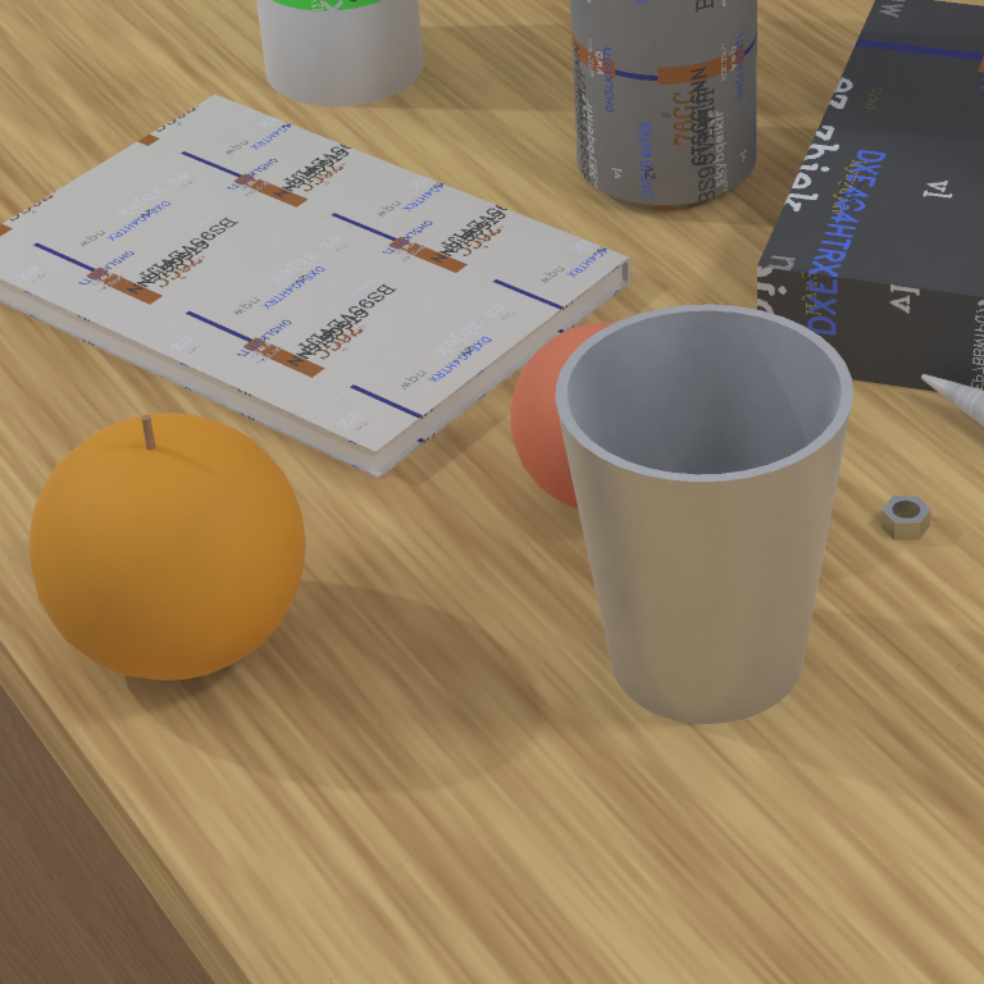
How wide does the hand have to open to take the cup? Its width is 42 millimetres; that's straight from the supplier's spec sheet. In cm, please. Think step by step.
Physical size ≈ 4.2 cm (as stated)
There's nothing to calculate: the width is 4.2 cm.
